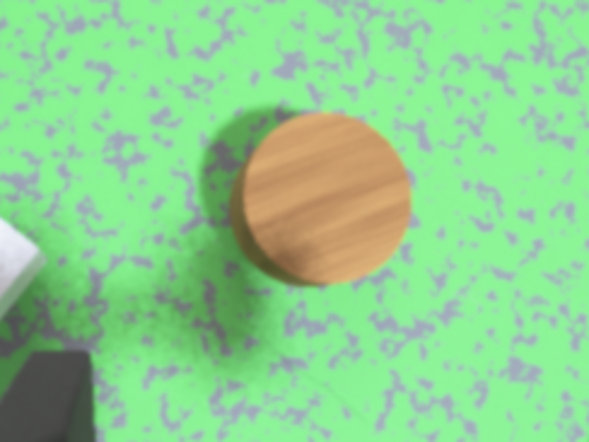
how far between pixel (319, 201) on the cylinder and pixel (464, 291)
5.2 cm.
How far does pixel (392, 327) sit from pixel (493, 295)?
2.8 cm.
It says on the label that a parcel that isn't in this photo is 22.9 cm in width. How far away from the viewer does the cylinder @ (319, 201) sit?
20.6 cm.
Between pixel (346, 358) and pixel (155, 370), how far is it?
4.7 cm.
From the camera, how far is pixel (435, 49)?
24.1 cm.
